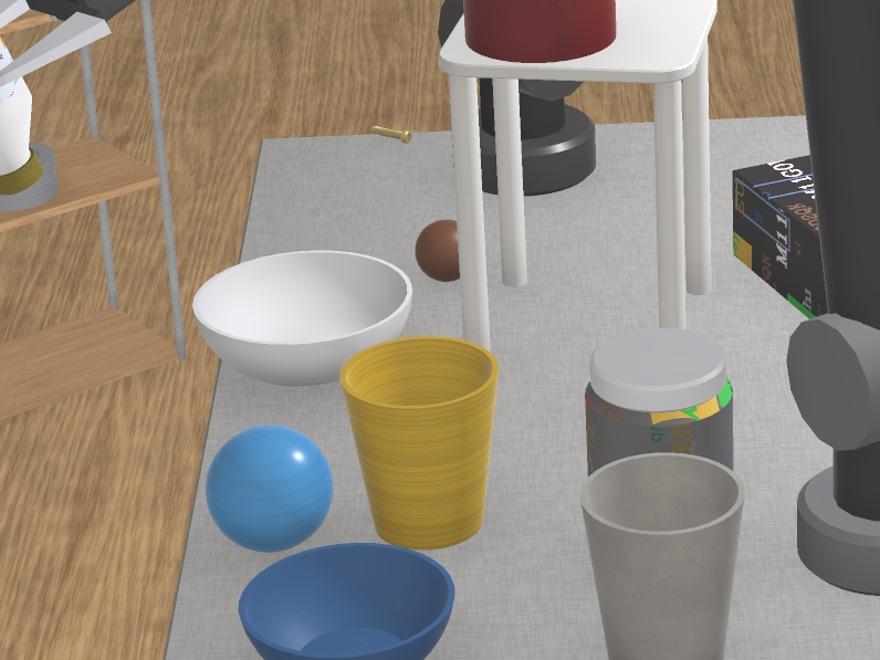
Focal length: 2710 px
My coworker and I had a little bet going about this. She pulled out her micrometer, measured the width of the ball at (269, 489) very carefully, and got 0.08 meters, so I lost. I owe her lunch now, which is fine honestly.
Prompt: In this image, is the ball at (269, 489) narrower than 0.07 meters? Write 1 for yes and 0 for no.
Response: 0

